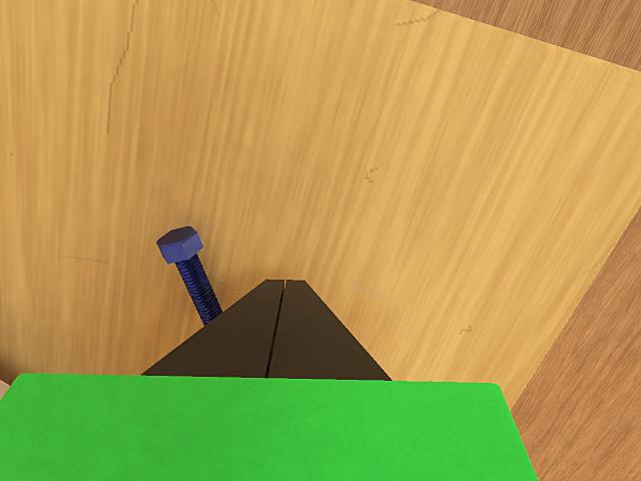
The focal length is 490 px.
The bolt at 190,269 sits 16.2 centimetres from the camera.
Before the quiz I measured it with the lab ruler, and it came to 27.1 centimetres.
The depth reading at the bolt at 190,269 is 27.1 centimetres.
